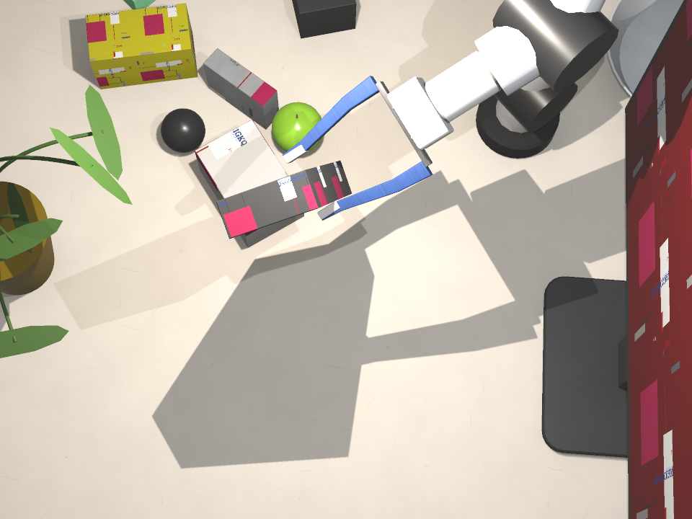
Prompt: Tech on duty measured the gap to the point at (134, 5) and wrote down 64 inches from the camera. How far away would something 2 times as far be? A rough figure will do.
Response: 128 inches

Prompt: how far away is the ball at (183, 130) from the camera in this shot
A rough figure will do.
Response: 60 inches

